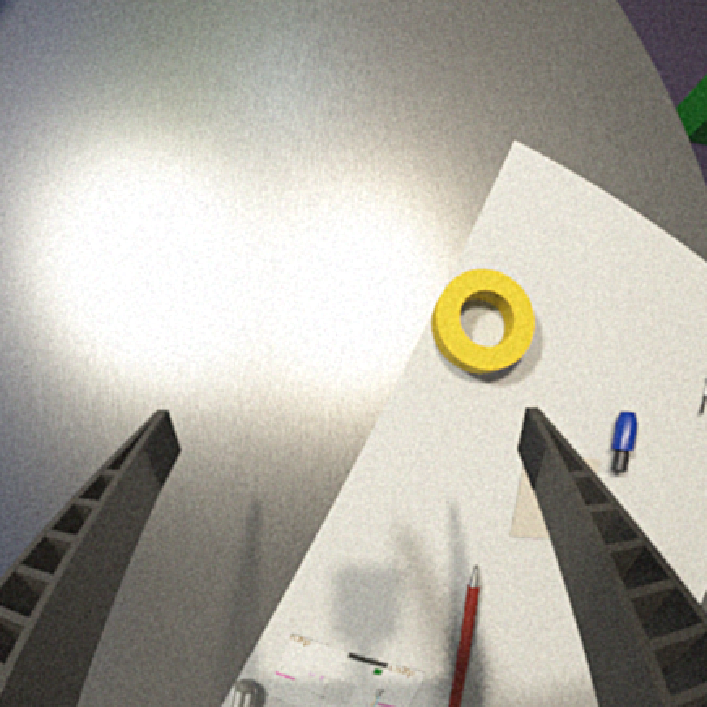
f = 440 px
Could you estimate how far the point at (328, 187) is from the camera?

about 26.6 cm

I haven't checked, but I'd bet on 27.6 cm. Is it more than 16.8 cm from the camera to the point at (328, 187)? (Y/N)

Y

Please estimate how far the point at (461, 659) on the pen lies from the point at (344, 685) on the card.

about 7.3 cm

